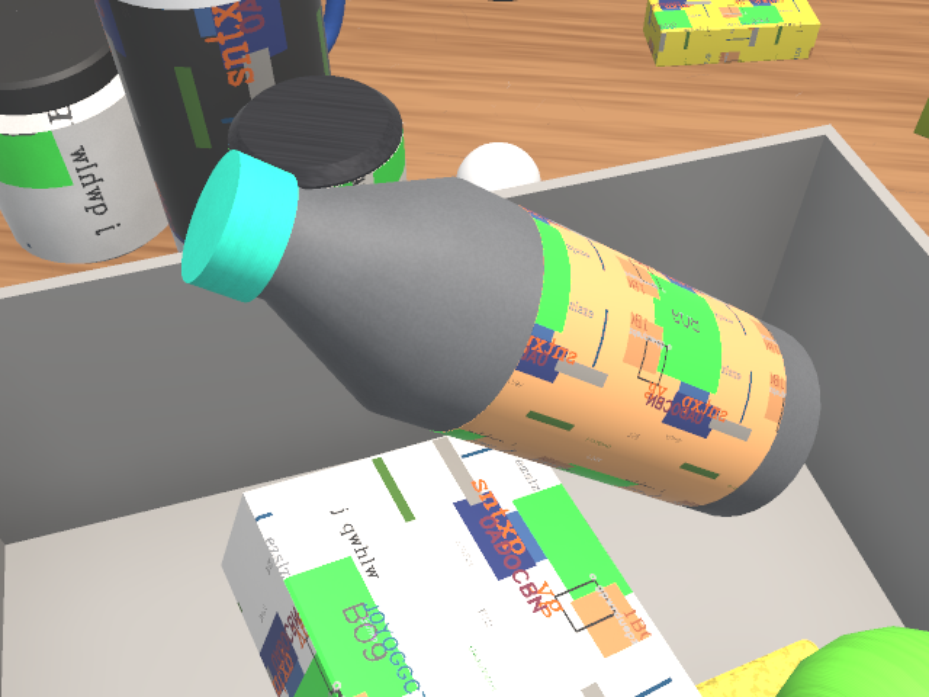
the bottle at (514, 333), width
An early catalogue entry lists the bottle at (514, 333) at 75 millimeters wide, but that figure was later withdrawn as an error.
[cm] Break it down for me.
Depth ≈ 22.6 cm
Opposite edges: (468, 440), (538, 214)
Apparent size = √((538 - 468)² + (440 - 214)²) = 237 px
Focal length ≈ 950 px
Real size = depth × apparent size / focal length = 22.6 × 237 / 950 = 5.6 cm
